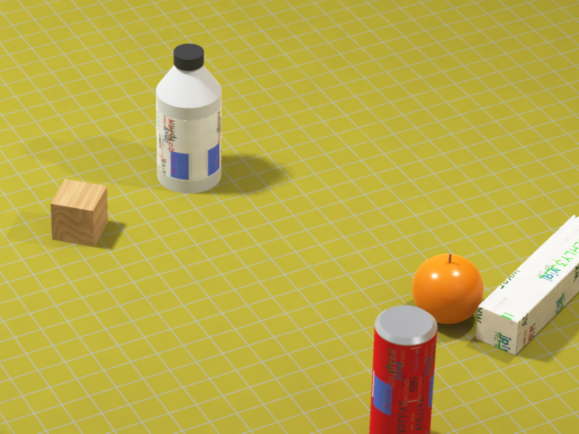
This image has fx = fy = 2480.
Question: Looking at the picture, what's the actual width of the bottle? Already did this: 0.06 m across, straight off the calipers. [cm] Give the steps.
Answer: Actual span = 6.0 cm (as stated)
No estimate is needed, so the answer is 6.0 cm.
